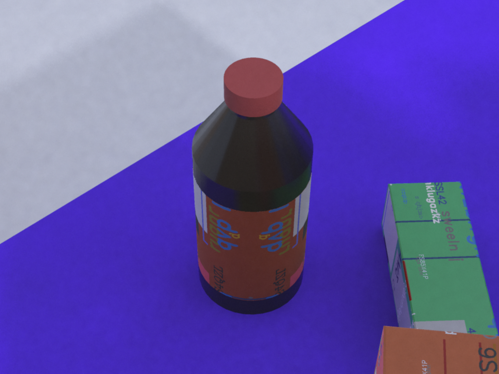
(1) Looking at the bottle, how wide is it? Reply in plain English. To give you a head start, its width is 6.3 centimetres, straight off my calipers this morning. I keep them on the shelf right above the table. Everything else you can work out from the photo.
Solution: Width-wise, the bottle comes in at 6.3 centimetres.
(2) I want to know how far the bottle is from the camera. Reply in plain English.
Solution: The bottle has a depth from the camera of 50.5 centimetres.
